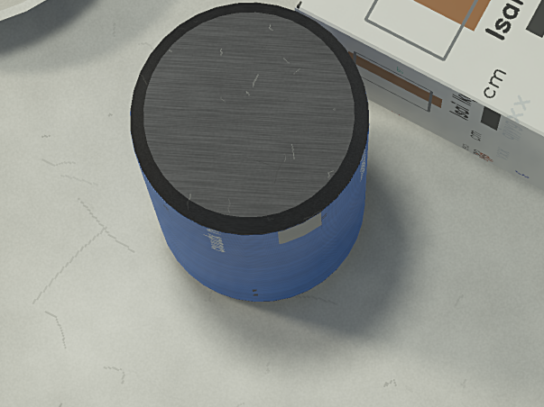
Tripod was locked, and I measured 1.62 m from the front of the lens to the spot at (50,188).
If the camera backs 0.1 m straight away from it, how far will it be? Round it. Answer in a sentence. It works out to 1.72 m.
